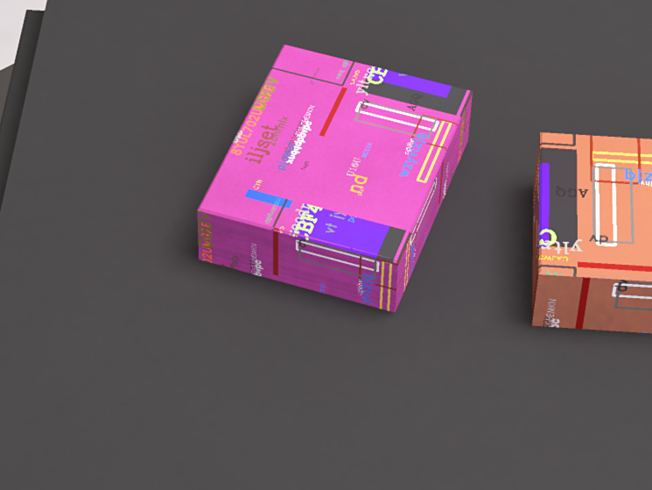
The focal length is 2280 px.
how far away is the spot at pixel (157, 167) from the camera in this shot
820 mm

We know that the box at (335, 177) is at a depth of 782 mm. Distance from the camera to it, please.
782 mm

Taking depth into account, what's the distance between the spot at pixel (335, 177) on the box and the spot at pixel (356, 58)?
92 mm

